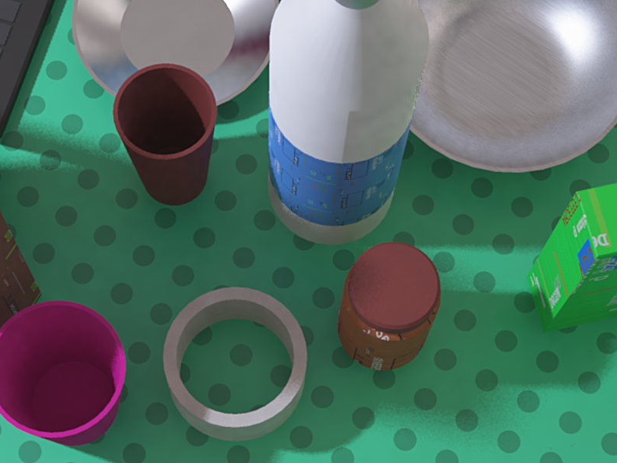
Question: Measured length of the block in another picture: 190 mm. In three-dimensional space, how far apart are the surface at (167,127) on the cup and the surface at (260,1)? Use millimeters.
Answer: Around 122 mm.

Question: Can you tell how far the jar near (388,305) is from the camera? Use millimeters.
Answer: Around 907 mm.

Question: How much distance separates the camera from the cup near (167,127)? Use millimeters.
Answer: Around 1018 mm.

